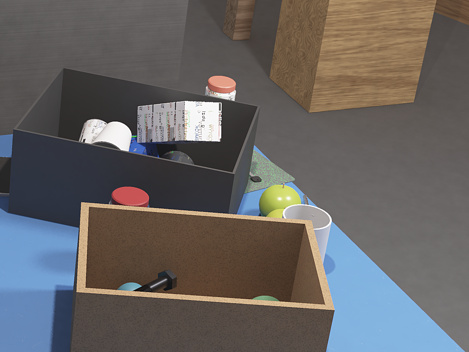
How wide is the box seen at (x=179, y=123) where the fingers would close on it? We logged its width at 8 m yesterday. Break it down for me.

8 m can't be right, so I'll go by the picture.
Depth ≈ 228.2 cm
Opposite edges: (179, 101), (179, 143)
Span in the image = 143 - 101 = 42 px
Focal length ≈ 1270 px
Real span = depth * span in the image / focal length = 228.2 * 42 / 1270 = 7.5 cm
